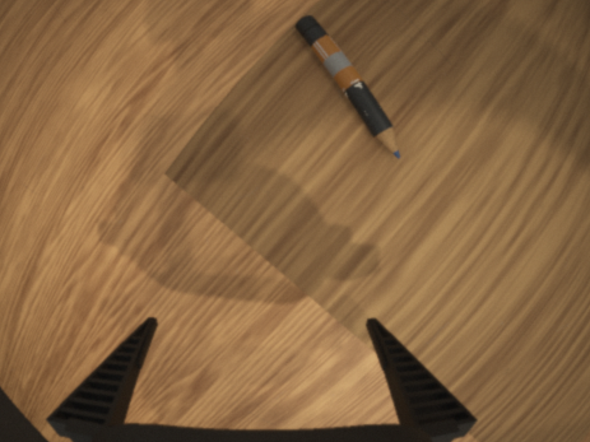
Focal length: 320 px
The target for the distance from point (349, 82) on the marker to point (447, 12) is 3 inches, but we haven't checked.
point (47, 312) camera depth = 7 inches.
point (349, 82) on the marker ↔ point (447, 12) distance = 4 inches.
